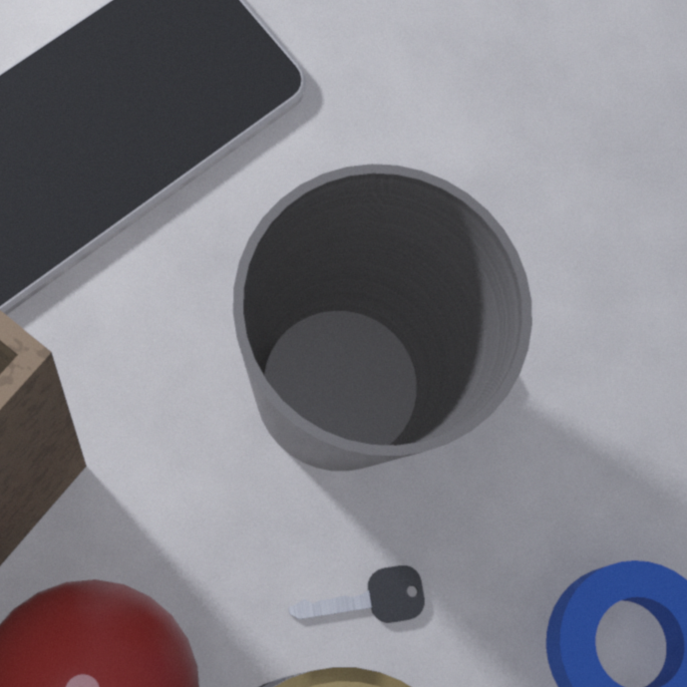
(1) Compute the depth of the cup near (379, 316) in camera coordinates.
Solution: It's roughly 0.527 metres from the lens.
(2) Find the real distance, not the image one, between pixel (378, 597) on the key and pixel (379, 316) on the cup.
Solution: Straight line: 0.101 metres.
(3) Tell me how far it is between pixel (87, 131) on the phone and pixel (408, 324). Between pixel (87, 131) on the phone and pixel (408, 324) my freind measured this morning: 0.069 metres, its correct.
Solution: 0.069 metres
